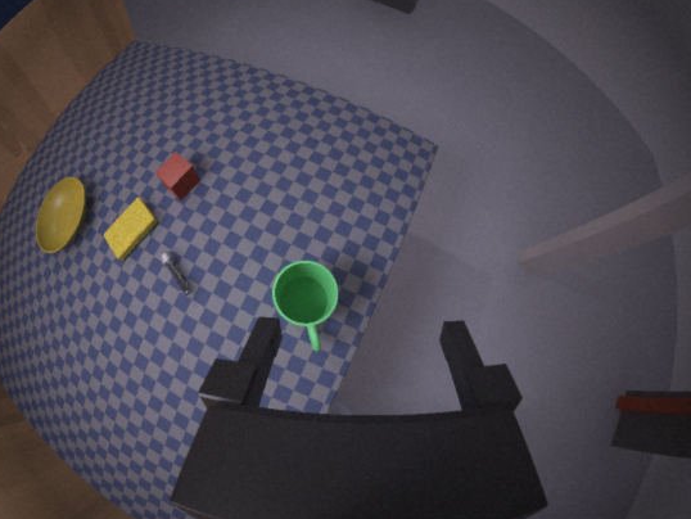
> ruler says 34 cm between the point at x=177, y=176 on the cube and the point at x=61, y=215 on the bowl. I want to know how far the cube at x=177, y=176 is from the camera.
approximately 39.5 cm
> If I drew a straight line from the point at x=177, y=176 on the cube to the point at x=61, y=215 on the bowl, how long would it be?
34 cm
